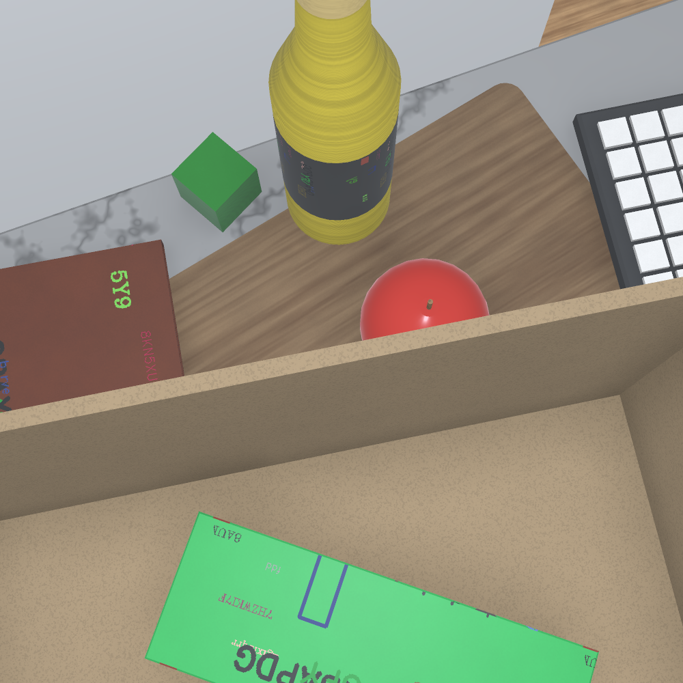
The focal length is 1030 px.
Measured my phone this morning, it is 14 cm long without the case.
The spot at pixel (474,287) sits 53 cm from the camera.
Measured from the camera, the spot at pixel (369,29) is 41 cm away.
